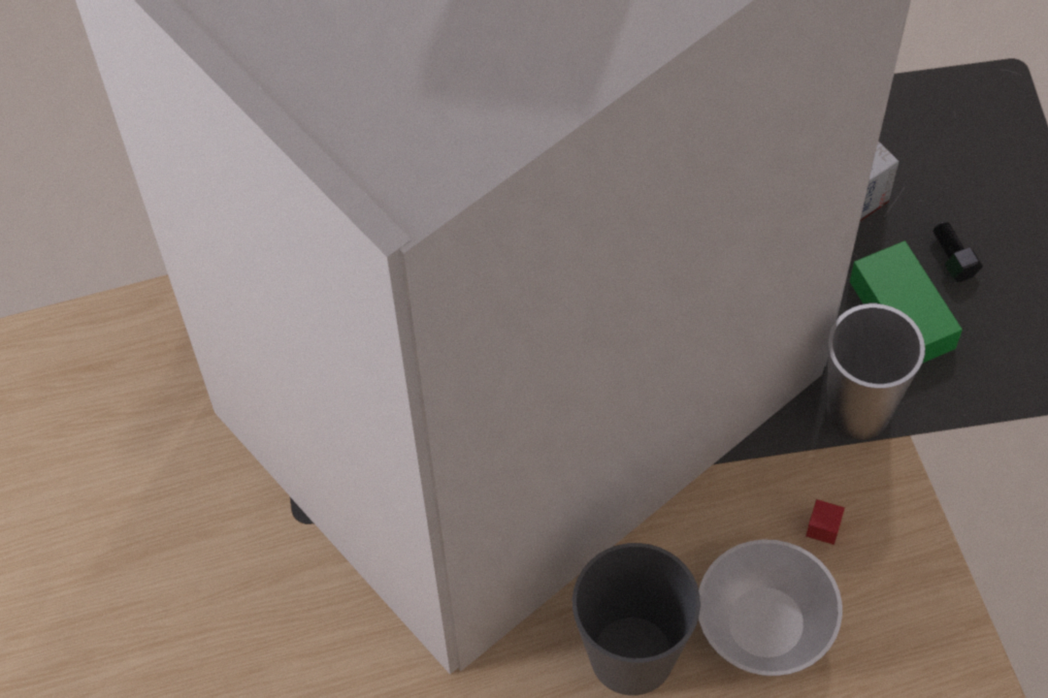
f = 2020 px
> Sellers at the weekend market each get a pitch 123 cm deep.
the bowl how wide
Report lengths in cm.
10
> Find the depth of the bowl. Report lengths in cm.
153
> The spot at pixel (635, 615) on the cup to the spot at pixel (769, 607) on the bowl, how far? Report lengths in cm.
10
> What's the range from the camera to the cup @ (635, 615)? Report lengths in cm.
152
